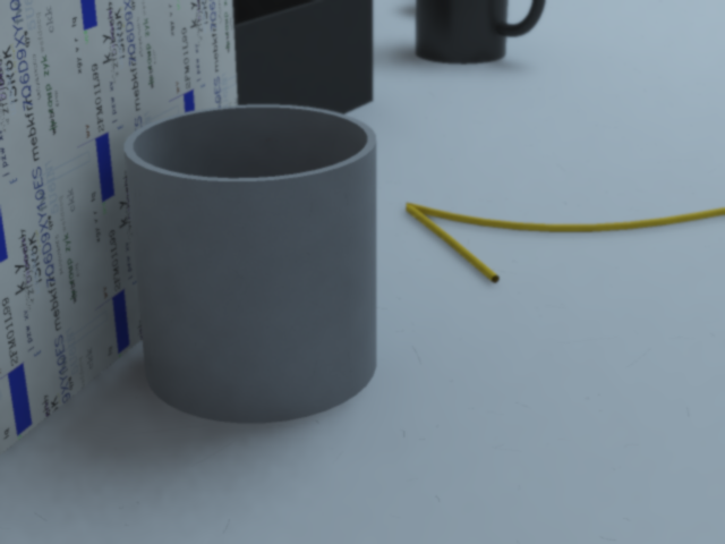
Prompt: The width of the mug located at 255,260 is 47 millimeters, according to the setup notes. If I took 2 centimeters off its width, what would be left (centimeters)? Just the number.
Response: 2.7

